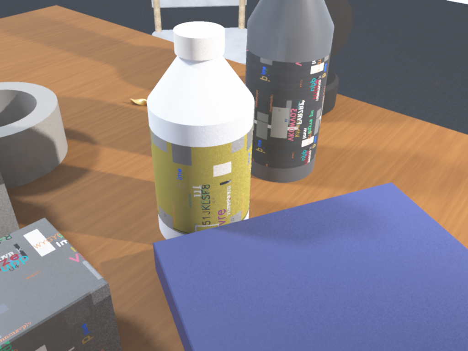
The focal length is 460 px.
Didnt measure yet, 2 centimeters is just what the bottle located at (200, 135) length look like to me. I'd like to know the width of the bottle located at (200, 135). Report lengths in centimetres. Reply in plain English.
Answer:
6.6 cm or so.
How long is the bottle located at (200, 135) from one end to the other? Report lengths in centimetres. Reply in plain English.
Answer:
That's around 13.3 cm.
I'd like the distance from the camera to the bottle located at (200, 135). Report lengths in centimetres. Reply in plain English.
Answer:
Looks like 27.1 cm.
